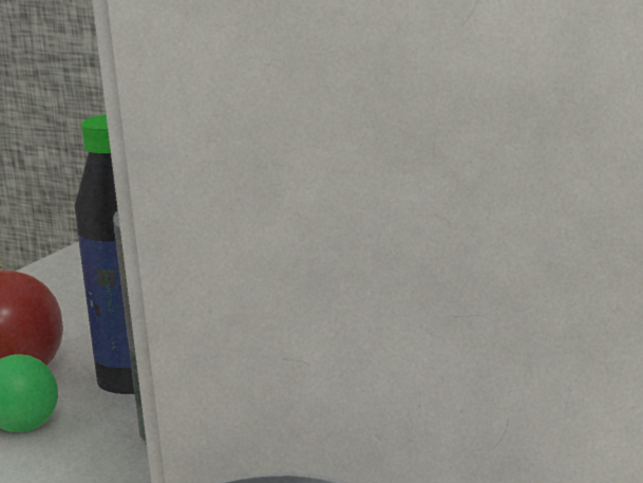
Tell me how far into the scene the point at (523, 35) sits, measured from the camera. approximately 83 centimeters
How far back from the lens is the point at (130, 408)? approximately 124 centimeters
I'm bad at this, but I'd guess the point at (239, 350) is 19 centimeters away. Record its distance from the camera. approximately 90 centimeters
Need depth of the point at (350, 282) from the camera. approximately 88 centimeters
